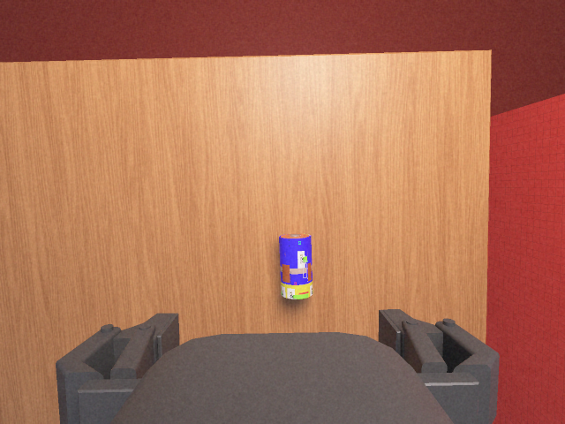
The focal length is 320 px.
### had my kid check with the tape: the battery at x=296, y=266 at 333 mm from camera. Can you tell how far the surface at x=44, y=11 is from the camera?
1007 mm.

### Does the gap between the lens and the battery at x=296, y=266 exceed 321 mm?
Yes.

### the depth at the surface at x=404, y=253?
372 mm.

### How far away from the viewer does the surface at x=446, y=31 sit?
1056 mm.

